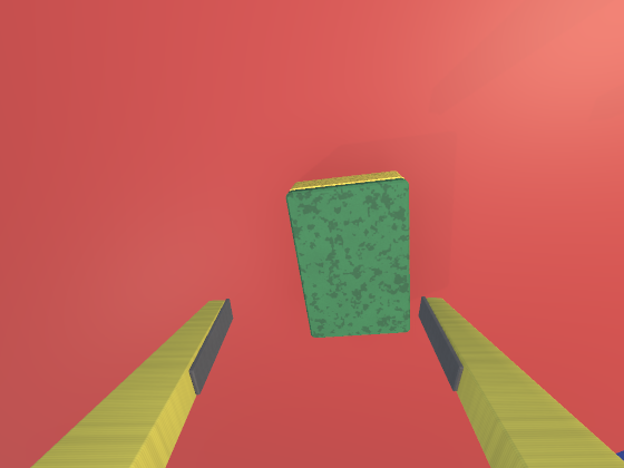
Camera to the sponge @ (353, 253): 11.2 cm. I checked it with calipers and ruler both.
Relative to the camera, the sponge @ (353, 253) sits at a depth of 11.2 cm.
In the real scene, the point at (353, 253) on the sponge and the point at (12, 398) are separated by 26.7 cm, point to point.
